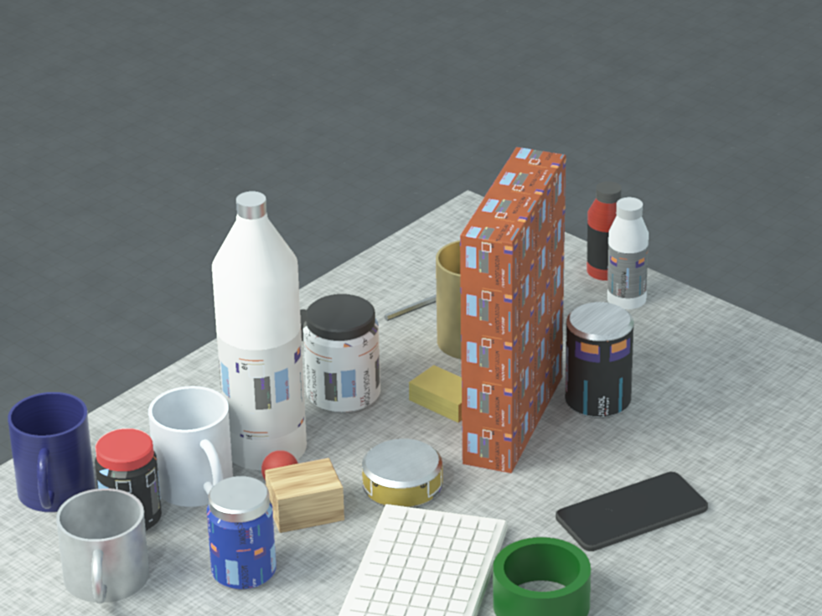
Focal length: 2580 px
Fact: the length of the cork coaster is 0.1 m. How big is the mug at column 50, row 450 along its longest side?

Around 0.12 m

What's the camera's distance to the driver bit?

Around 3.02 m

